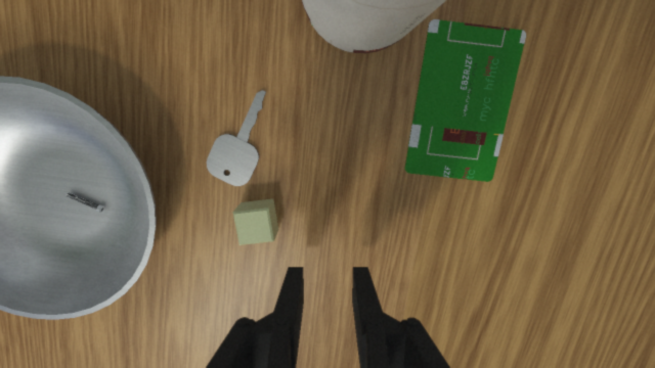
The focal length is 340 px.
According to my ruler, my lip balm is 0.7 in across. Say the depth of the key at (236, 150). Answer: Estimated at 7.8 in.
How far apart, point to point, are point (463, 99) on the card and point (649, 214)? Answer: The distance is about 5.6 in.
